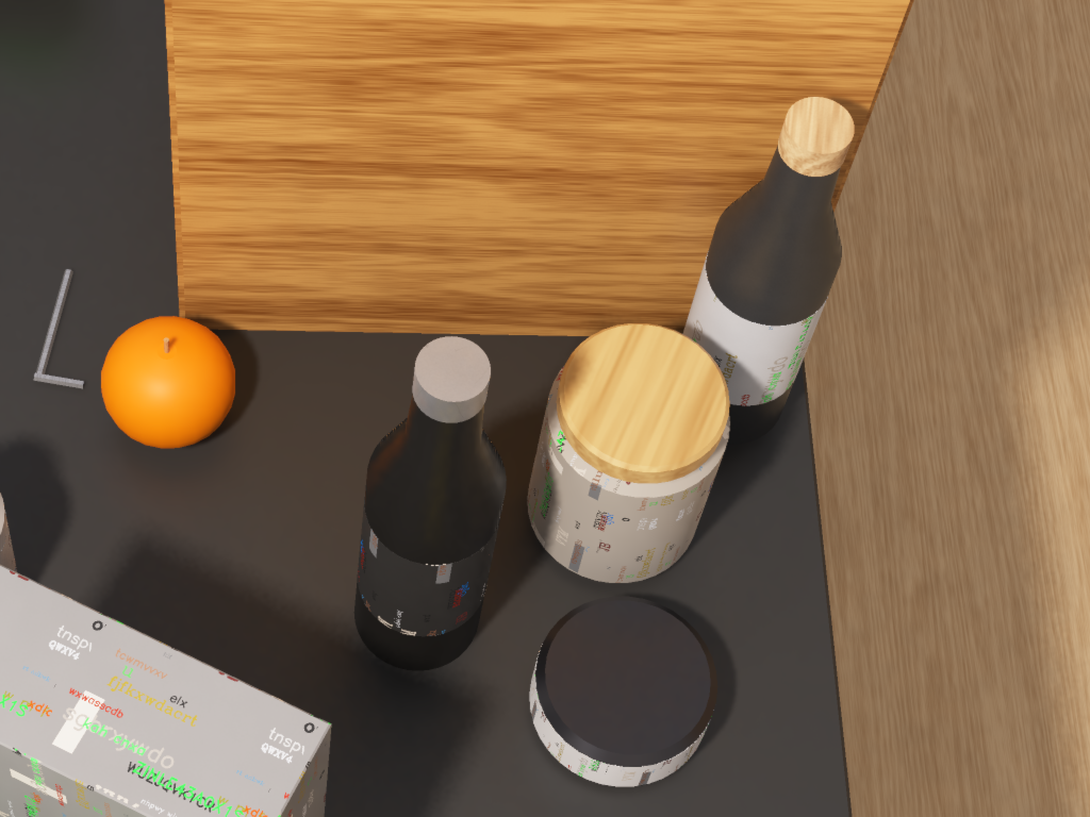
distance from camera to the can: 1092 mm.
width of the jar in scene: 82 mm.
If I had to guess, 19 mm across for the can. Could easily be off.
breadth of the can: 84 mm.
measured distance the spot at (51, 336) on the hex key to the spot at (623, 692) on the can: 341 mm.
